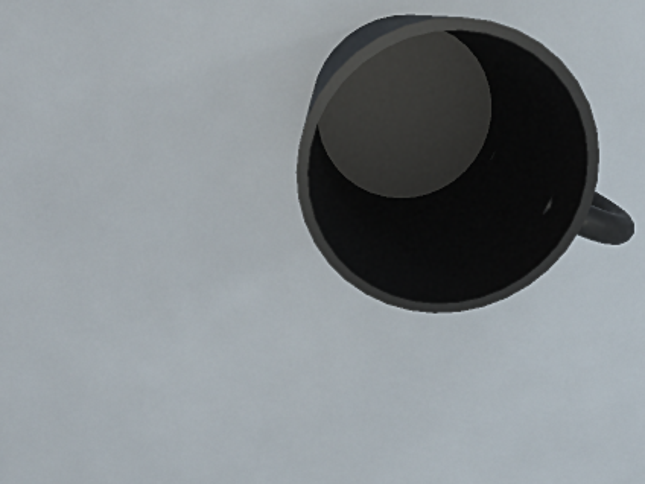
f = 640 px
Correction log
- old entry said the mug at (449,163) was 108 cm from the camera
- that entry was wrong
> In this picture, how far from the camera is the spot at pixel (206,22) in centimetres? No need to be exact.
27
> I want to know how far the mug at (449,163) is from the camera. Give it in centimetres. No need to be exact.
28
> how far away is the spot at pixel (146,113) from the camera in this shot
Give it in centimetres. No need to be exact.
28
